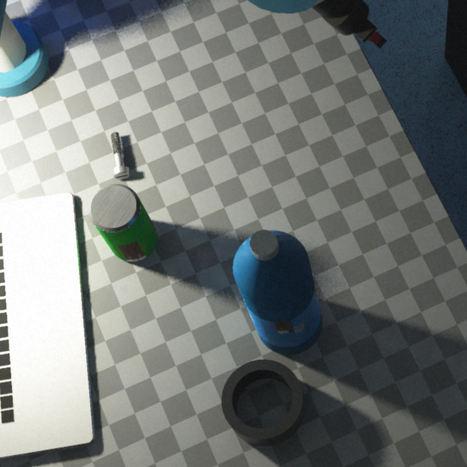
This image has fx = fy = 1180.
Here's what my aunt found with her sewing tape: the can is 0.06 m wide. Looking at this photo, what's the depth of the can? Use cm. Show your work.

True size = 6.0 cm, as given
Opposite edges: (102, 235), (145, 209)
Size in pixels = √((145 − 102)² + (235 − 209)²) = 50 px
Distance = focal length × true size / size in pixels = 1180 × 6.0 / 50 = 141.6 cm
